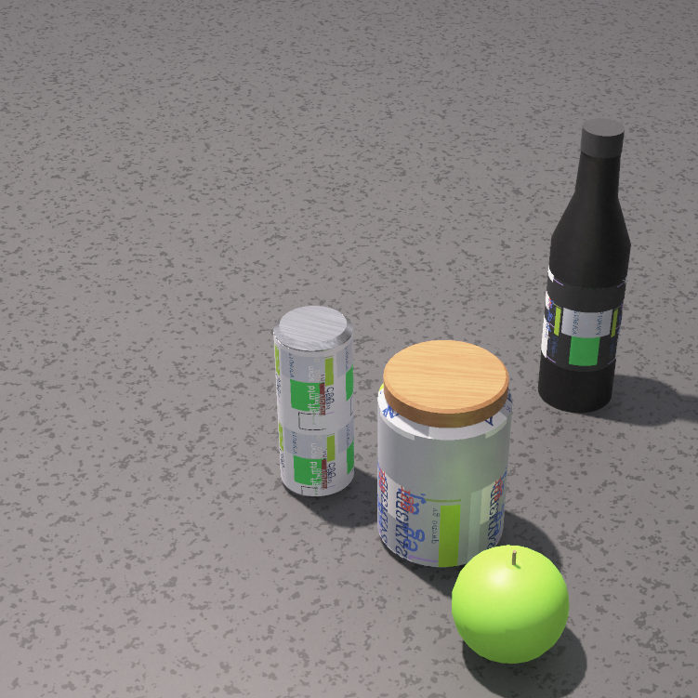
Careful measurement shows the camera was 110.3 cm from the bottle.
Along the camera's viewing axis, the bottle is 110.3 cm out.
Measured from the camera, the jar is 93.6 cm away.
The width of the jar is 9.7 cm.
